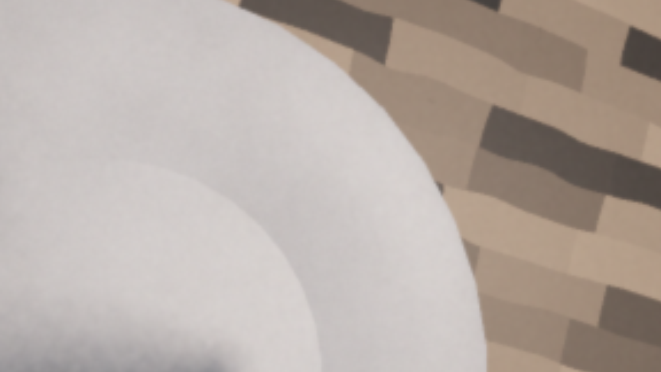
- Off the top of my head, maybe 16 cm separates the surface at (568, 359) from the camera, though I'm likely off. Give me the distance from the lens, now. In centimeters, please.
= 21.1
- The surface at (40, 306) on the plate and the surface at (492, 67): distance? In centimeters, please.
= 15.8
